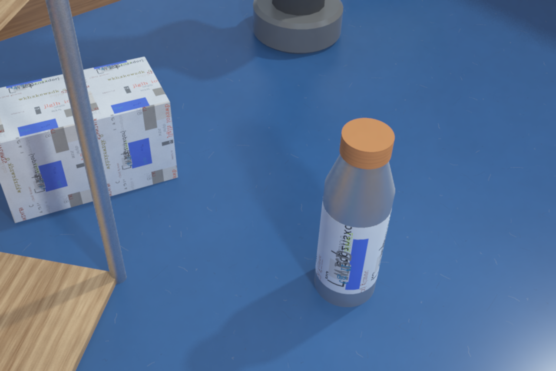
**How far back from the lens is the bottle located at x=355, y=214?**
It's roughly 390 millimetres from the lens.

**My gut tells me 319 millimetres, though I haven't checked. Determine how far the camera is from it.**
Close to 390 millimetres.

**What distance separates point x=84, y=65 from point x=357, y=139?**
I get 377 millimetres.

